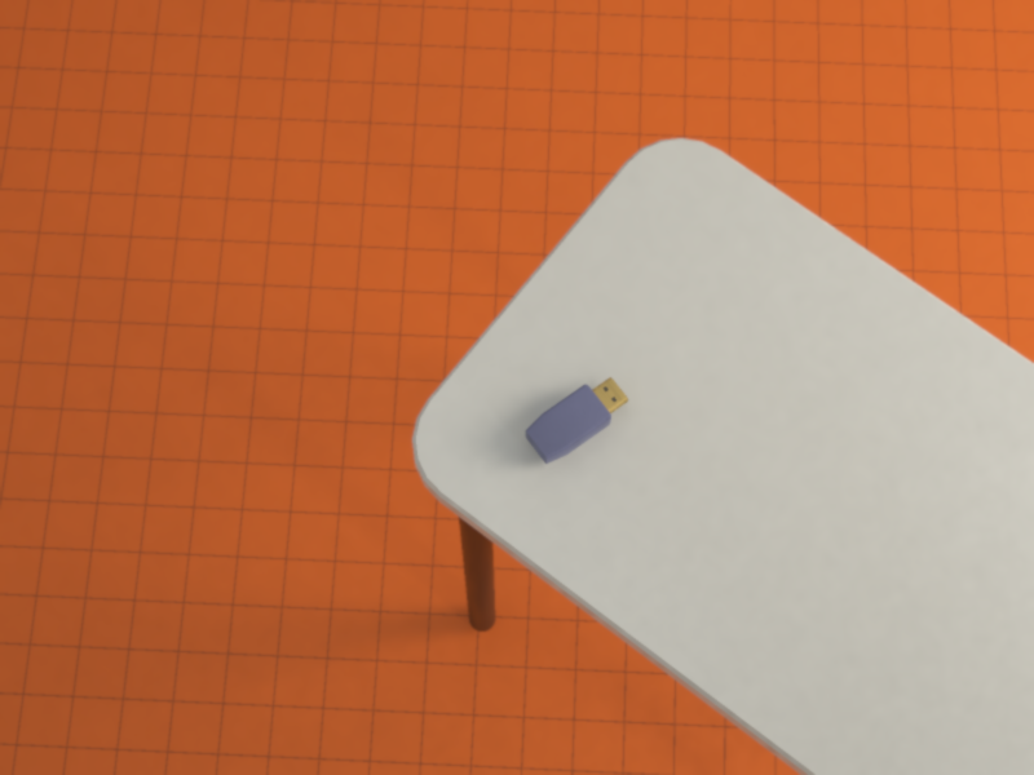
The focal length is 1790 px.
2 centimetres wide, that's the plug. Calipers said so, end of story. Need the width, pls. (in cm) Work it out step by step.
Physical span ≈ 2.0 cm (from the question)
There's nothing to calculate: the width is 2.0 cm.
